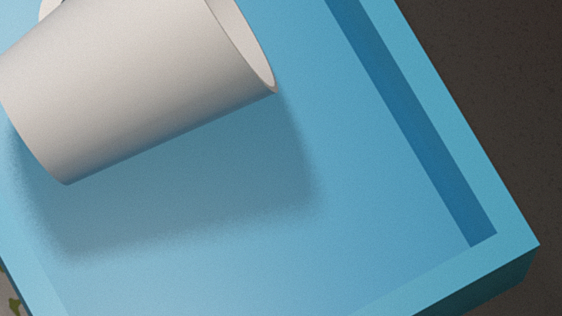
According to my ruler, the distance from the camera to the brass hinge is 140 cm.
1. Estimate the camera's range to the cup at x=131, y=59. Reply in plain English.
That's 112.6 cm.
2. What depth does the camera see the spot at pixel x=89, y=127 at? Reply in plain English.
113.8 cm, roughly.
